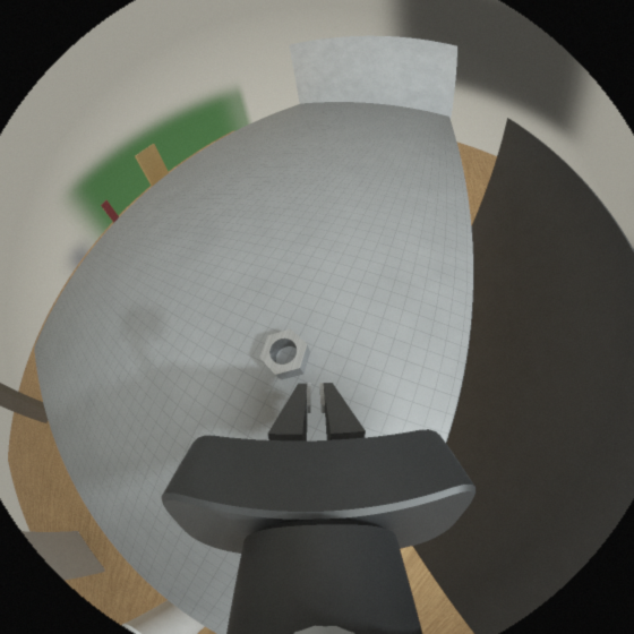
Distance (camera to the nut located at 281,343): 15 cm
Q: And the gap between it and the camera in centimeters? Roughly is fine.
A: 15 cm.
